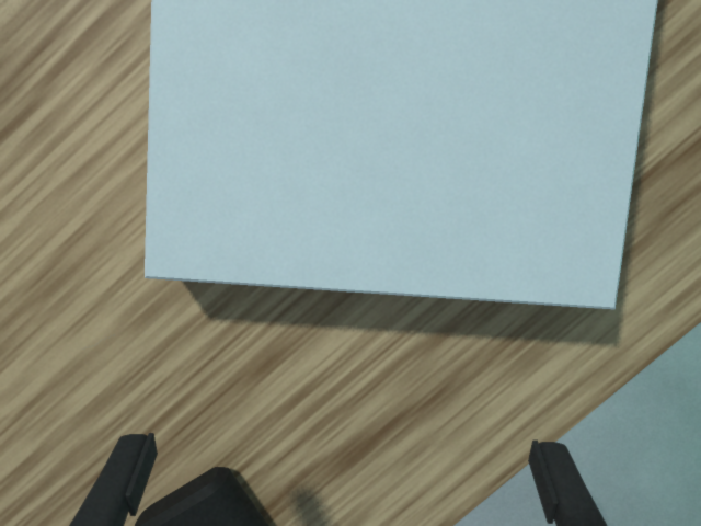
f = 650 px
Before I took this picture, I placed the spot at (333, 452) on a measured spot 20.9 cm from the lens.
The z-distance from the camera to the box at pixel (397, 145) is 16.8 cm.
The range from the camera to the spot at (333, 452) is 20.9 cm.
